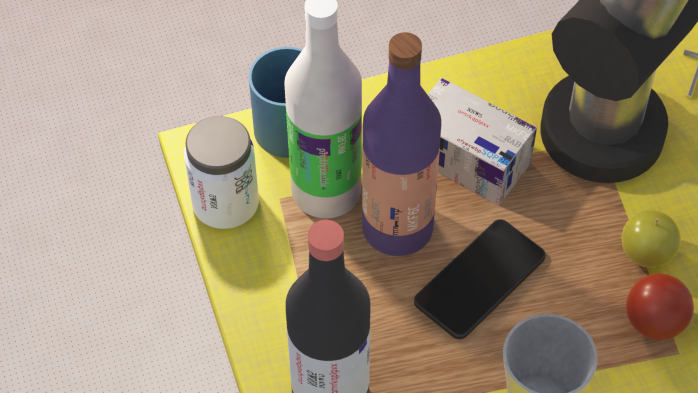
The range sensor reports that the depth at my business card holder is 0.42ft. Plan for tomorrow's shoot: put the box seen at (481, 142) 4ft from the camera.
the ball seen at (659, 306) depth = 5ft
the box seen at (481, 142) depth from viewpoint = 5ft
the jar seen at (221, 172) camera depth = 5ft
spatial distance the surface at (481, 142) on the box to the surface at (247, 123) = 1ft
